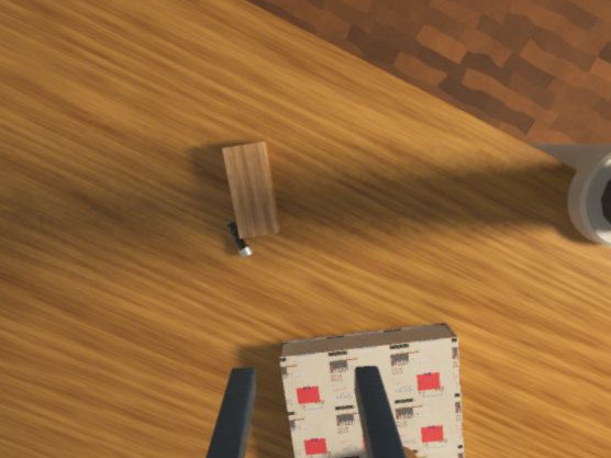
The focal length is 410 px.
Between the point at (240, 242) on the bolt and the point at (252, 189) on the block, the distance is 5 centimeters.
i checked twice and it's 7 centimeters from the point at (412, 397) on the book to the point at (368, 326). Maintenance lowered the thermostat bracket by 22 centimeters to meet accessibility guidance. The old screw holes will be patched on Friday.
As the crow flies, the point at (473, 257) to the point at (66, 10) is 39 centimeters.
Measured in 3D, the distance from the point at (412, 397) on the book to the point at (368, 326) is 7 centimeters.
